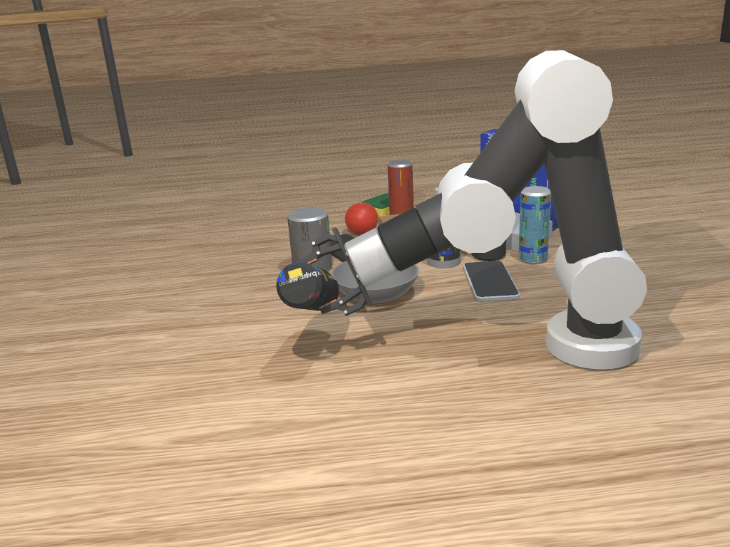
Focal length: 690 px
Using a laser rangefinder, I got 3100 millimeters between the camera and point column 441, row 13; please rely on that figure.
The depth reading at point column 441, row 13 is 3100 millimeters.
